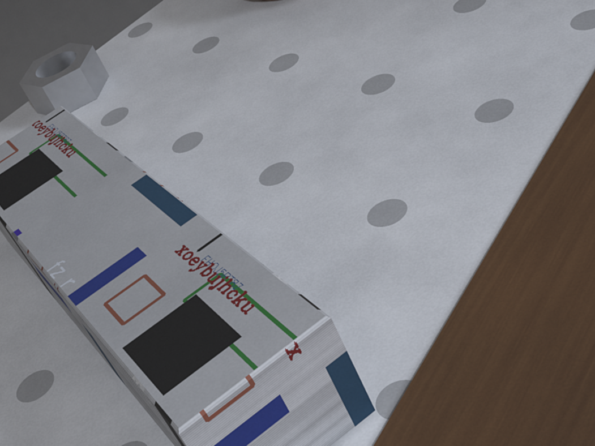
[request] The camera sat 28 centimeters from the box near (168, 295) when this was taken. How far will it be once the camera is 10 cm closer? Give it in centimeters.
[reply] That comes to 18 cm.
